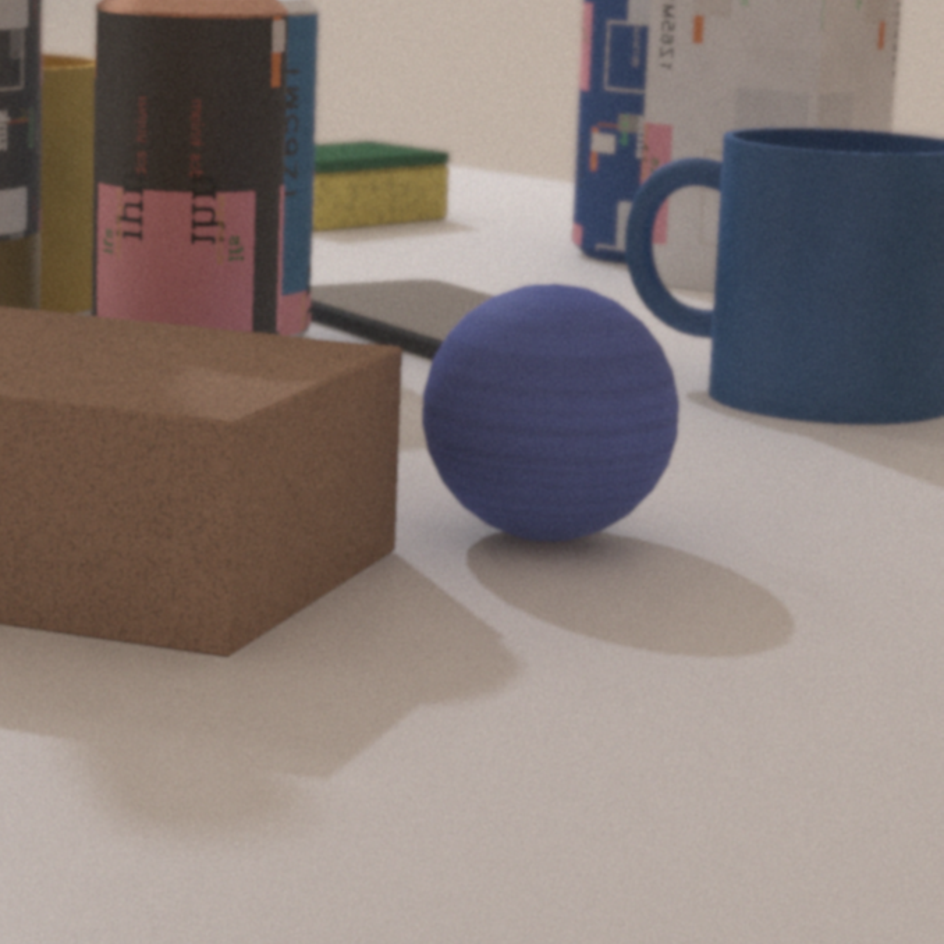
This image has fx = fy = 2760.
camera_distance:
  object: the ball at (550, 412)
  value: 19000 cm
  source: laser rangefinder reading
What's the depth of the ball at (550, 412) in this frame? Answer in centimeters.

I think there's been a mix-up: it looks like 68.2 cm, not 19000 cm.

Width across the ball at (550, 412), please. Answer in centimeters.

Approximately 6.5 cm

